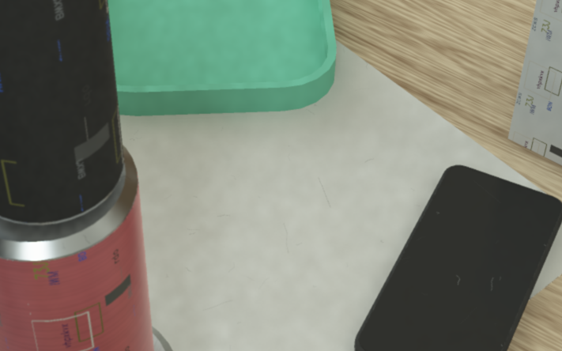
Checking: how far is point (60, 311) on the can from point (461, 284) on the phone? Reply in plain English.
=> Straight line: 10.3 inches.
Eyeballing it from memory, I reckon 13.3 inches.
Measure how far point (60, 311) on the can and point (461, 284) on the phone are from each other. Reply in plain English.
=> The distance is about 10.3 inches.
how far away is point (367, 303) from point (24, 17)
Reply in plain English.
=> Looks like 13 inches.
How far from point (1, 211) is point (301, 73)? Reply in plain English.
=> Roughly 14.2 inches in a straight line.
